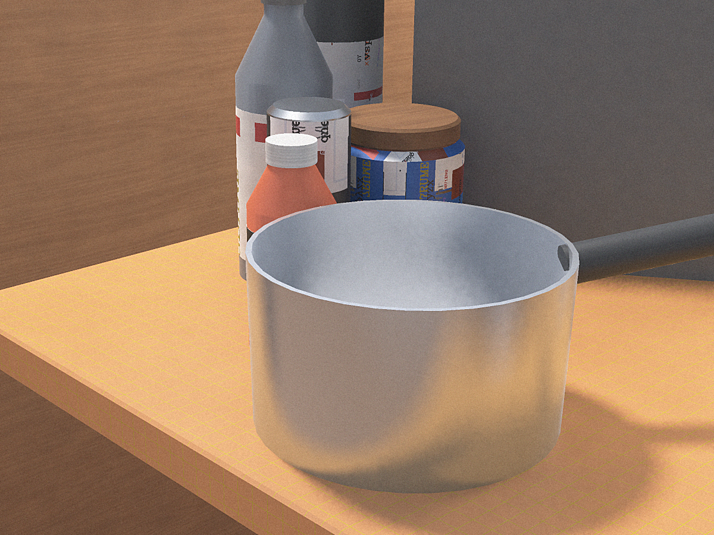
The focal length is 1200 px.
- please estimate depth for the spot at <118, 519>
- 52.3 inches
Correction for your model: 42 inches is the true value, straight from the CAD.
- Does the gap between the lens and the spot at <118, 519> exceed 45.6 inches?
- no
